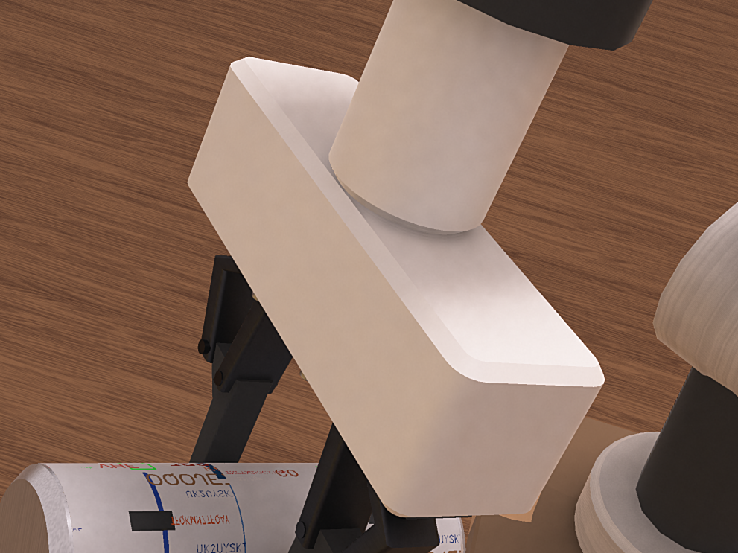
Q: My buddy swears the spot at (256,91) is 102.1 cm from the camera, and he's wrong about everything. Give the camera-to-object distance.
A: 37.4 cm
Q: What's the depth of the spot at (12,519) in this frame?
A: 37.5 cm
